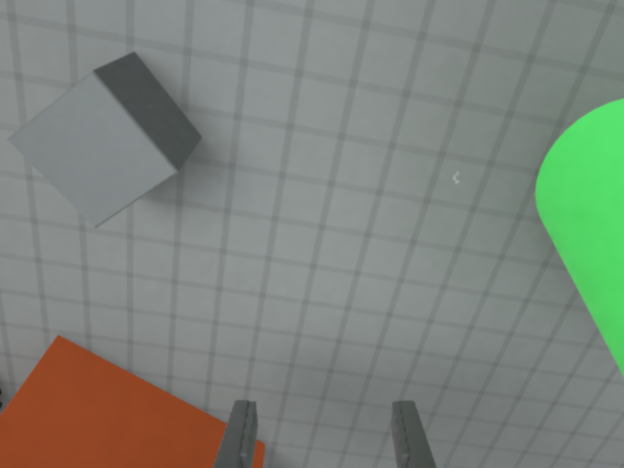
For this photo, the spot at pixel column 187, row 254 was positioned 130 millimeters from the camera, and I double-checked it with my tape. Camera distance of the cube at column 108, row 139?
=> The camera is separated from the cube at column 108, row 139 by 91 millimeters.
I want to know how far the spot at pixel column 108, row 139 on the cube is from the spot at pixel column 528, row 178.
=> Straight-line distance, the spot at pixel column 108, row 139 on the cube to the spot at pixel column 528, row 178: 95 millimeters.
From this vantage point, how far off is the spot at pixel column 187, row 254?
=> In camera coordinates, the spot at pixel column 187, row 254 has a depth of 130 millimeters.
